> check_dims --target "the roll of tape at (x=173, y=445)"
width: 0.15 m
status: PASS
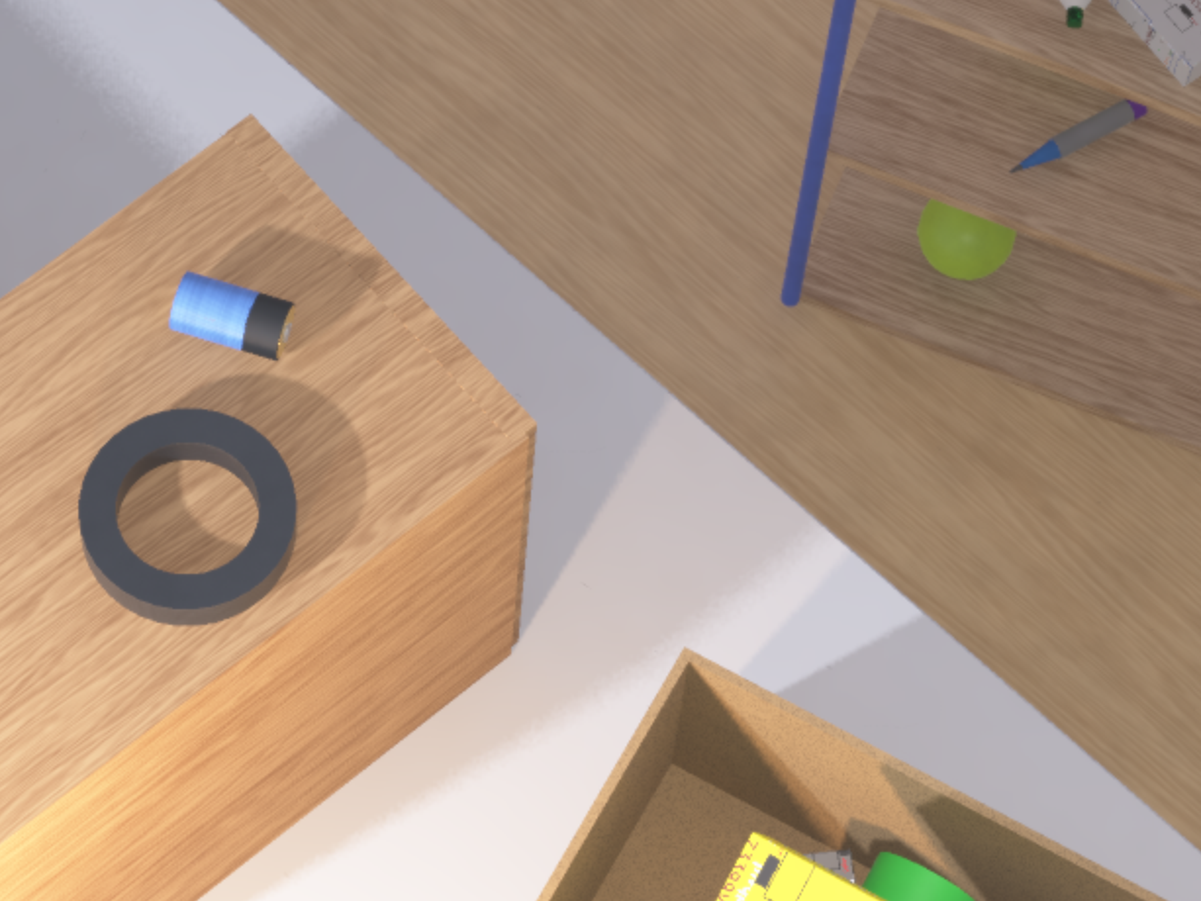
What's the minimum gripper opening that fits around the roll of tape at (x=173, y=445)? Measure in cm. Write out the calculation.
Real size = 15.0 cm (given)
Answer: 15.0 cm
